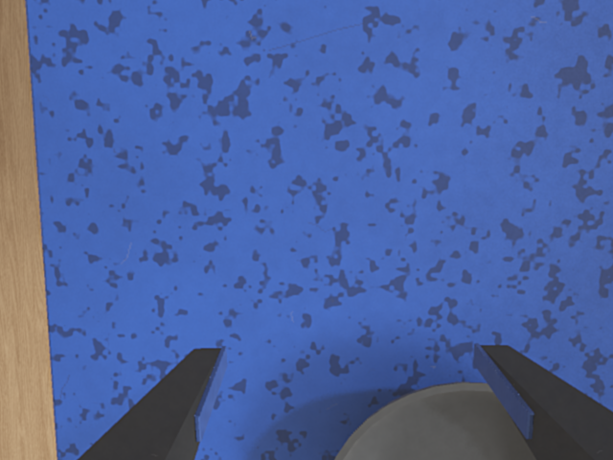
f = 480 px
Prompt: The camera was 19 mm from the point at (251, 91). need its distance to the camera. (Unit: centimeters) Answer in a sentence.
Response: Roughly 18.8 centimeters. The 19 mm figure must have the wrong number or unit.

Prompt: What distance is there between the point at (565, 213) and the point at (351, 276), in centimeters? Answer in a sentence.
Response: They're about 9 centimeters apart.

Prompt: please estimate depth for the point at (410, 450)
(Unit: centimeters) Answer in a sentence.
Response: It's roughly 21.3 centimeters from the lens.

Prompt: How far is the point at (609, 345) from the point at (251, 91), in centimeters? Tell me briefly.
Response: Straight line: 18.3 centimeters.

